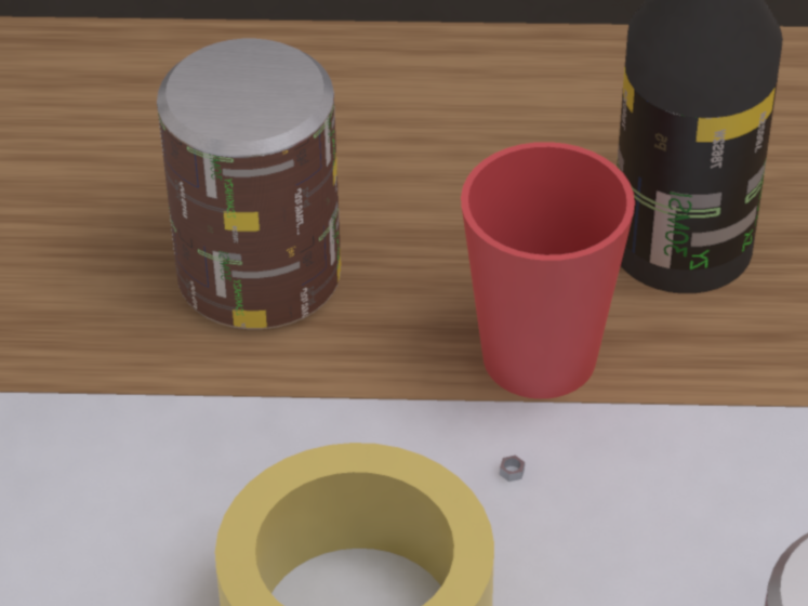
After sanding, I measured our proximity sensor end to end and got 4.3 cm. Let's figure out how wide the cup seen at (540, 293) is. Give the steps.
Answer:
Distance from the camera ≈ 95.0 cm
Edge pixels: (468, 251), (614, 287)
Span in pixels = √((614 - 468)² + (287 - 251)²) = 150 px
Focal length ≈ 2330 px
Real span = distance from the camera × span in pixels / focal length = 95.0 × 150 / 2330 = 6.1 cm
